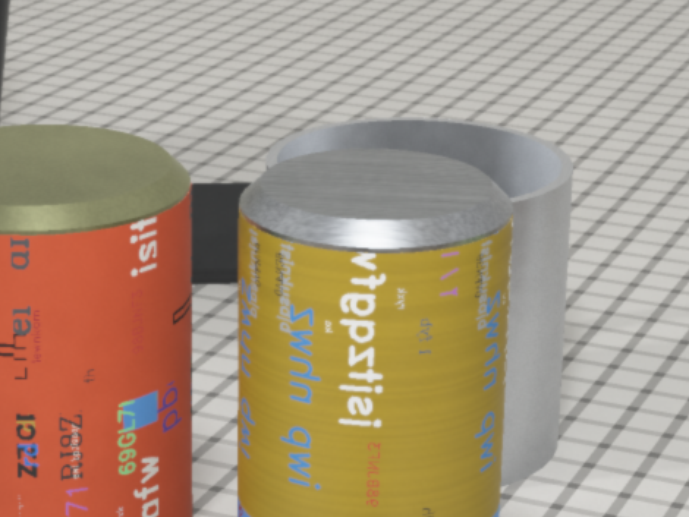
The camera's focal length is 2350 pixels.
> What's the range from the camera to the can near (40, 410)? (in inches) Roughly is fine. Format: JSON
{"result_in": 19}
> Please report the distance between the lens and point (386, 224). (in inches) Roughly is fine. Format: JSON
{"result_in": 17}
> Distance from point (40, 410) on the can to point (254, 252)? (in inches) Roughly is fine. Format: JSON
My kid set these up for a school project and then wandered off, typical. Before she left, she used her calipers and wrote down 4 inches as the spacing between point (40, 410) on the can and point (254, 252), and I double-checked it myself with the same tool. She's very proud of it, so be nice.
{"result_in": 4}
